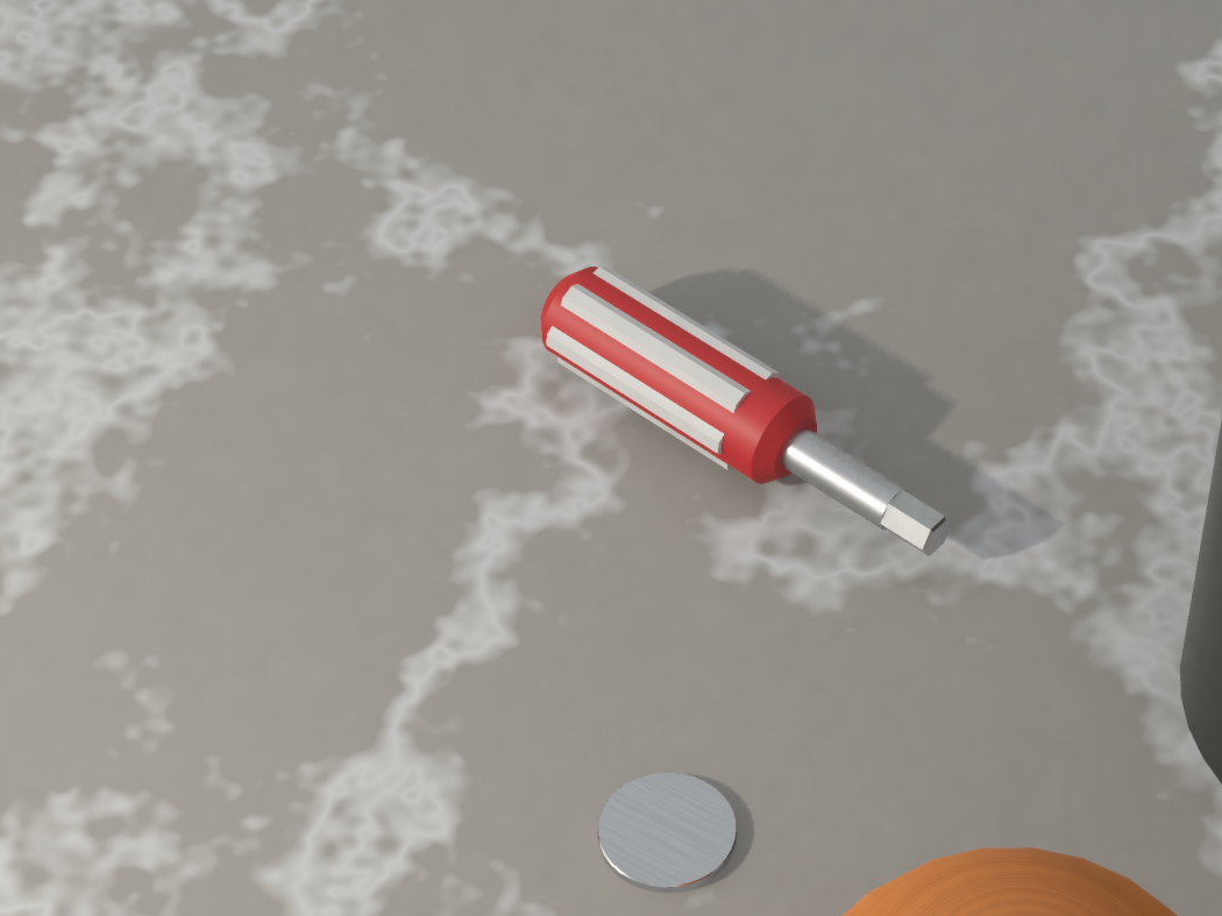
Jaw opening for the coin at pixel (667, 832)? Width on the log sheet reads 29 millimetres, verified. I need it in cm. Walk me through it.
Physical span = 2.9 cm (as stated)
So the width is 2.9 cm.
